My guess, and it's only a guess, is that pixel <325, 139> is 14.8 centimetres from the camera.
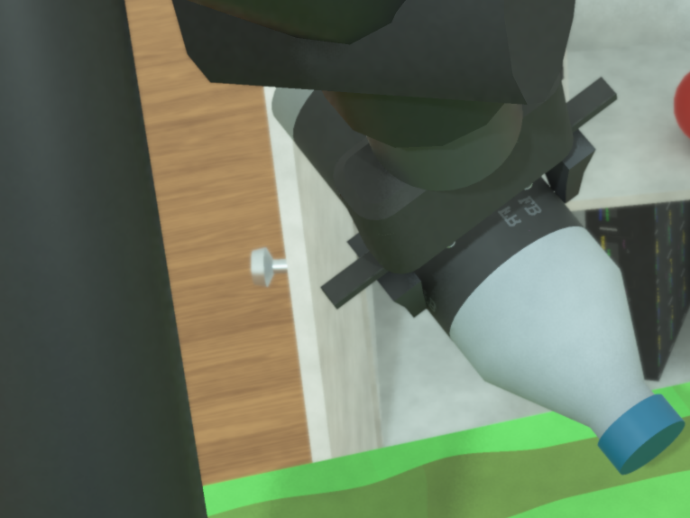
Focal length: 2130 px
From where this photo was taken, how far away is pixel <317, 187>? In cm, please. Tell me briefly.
Seen from the camera, pixel <317, 187> lies at a depth of 152.1 centimetres.
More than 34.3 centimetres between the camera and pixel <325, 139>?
Yes
